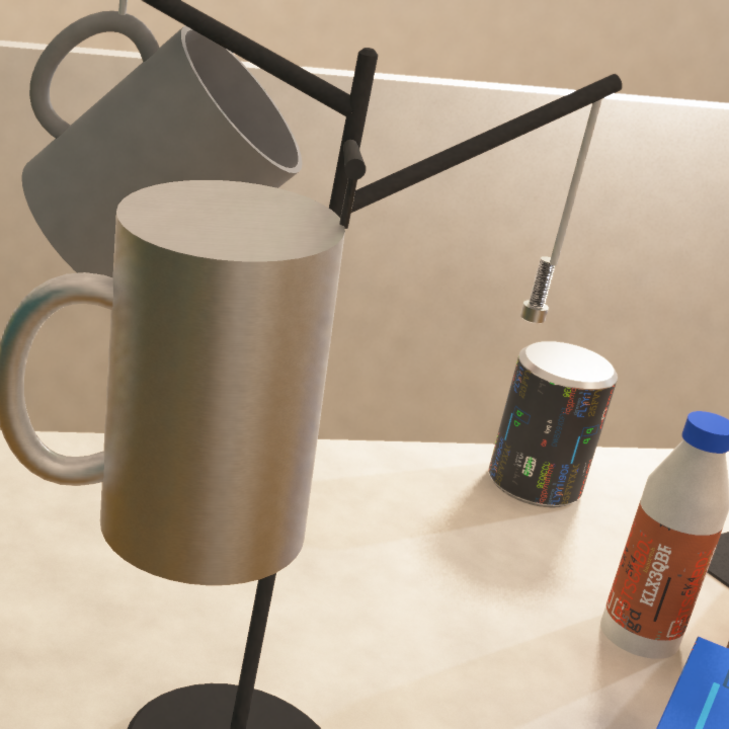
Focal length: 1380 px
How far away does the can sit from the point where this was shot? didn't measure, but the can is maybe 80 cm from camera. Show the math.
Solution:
Actual size ~ 12.6 cm
Edges: (528, 504), (574, 345)
Size in the image = sqrt((574 - 528)**2 + (504 - 345)**2) = 166 px
Distance from the camera = focal length * actual size / size in the image = 1380 * 12.6 / 166 = 104.7 cm
